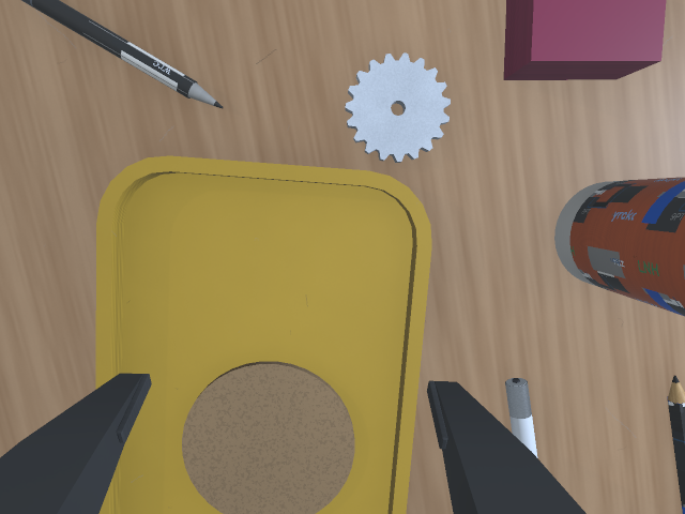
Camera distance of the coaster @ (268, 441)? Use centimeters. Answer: 23 cm
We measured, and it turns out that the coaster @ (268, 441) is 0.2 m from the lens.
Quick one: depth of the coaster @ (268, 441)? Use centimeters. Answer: 20 cm
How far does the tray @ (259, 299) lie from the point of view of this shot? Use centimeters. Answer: 19.6 cm
